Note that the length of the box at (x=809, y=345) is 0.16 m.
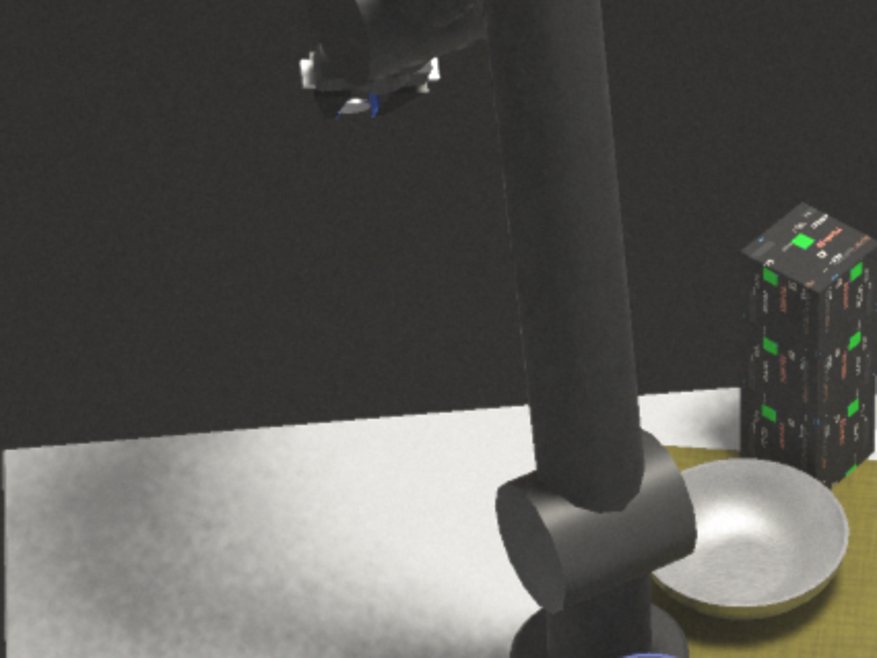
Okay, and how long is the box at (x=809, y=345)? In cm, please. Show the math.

Physical span = 16.0 cm, as given
Answer: 16.0 cm
